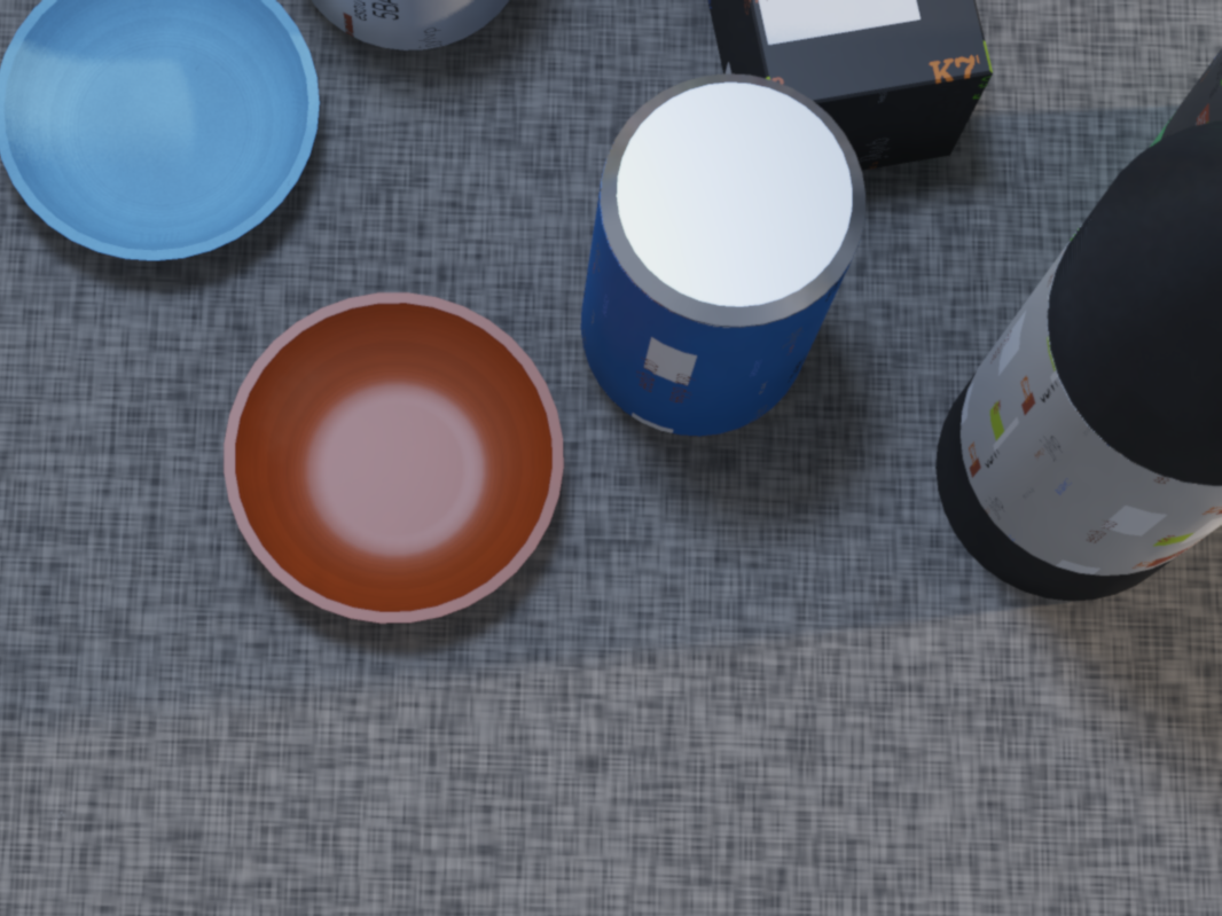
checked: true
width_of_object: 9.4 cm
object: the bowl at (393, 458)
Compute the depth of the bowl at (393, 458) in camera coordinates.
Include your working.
True span = 9.4 cm, as given
Edge pixels: (225, 457), (562, 457)
Span in the image = 562 - 225 = 337 px
Focal length ≈ 2640 px
Depth = focal length * true span / span in the image = 2640 * 9.4 / 337 = 73.6 cm
